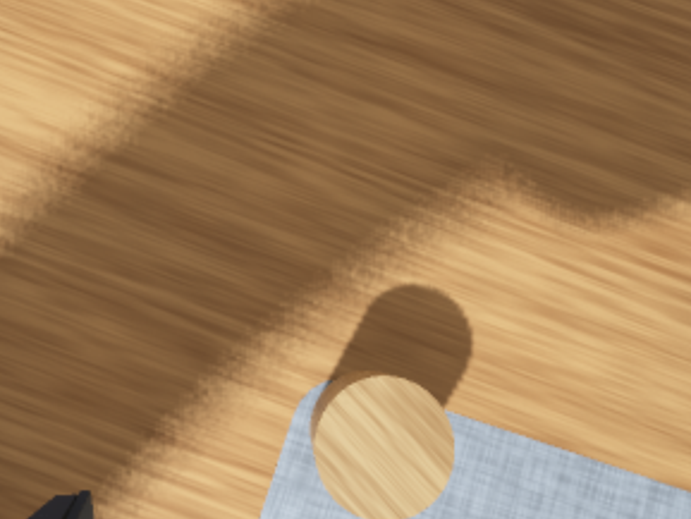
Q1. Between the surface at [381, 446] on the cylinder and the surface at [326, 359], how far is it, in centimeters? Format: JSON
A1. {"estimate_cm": 5.5}

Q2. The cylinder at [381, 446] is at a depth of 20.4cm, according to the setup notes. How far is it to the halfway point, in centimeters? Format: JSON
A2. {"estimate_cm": 10.2}

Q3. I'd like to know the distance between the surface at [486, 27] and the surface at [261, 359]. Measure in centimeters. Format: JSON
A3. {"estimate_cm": 14.8}

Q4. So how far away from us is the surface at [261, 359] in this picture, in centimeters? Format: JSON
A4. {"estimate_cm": 25.2}

